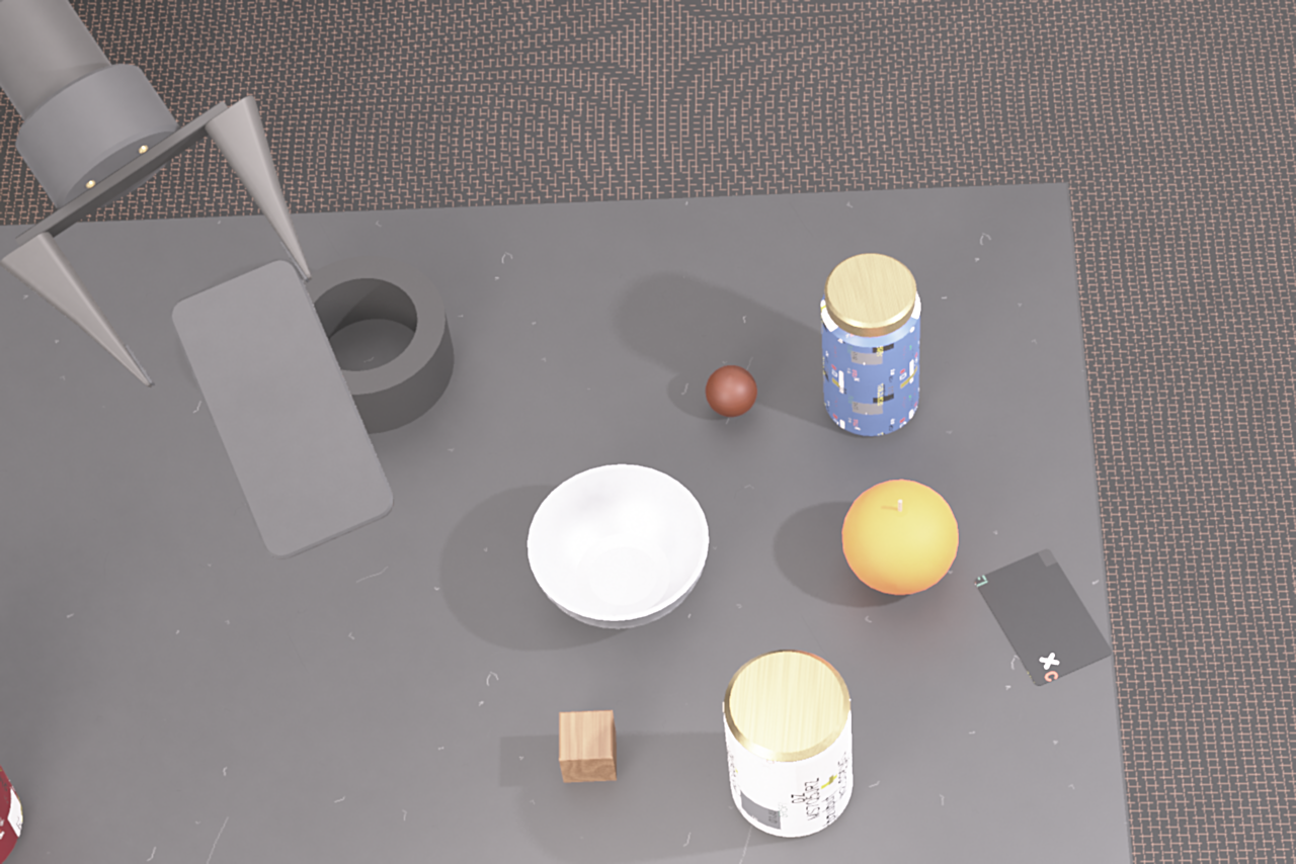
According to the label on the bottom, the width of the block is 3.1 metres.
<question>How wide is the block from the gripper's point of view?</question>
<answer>That 3.1 metres doesn't fit this picture. I'd estimate 0.03 metres.</answer>
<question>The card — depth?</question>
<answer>1.87 metres</answer>
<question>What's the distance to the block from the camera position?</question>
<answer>1.8 metres</answer>
